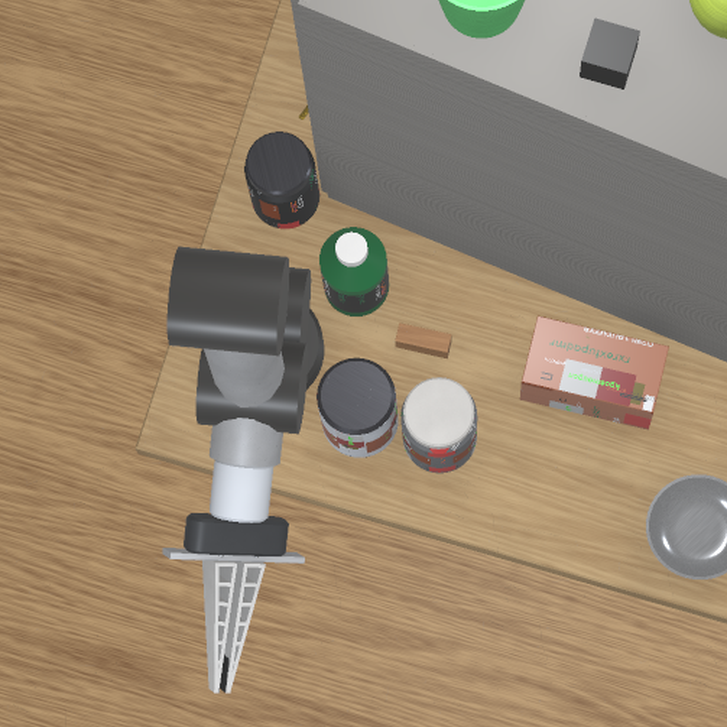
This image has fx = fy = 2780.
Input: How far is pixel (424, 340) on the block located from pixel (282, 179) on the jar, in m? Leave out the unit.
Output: 0.21
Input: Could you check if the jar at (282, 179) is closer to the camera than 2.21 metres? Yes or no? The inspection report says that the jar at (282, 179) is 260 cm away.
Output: No.
